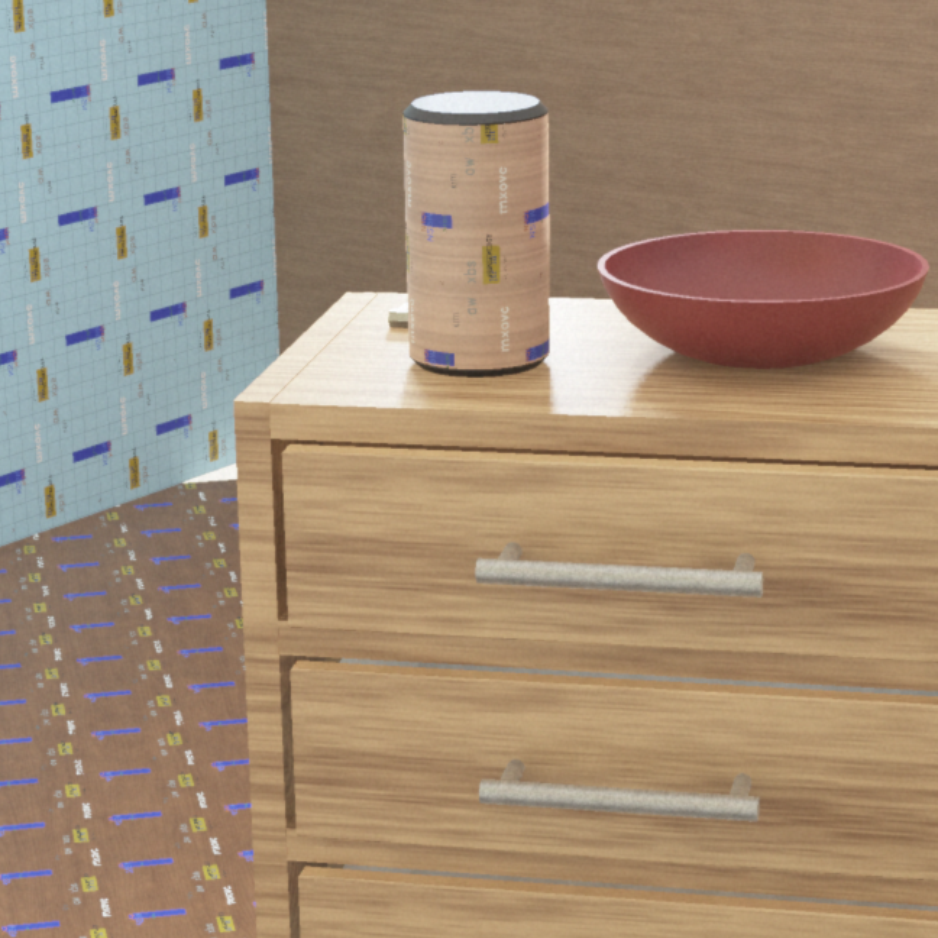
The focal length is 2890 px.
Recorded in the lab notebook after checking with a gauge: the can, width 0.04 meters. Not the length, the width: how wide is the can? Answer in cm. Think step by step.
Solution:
Physical size = 4.0 cm (your figure)
Answer: 4.0 cm
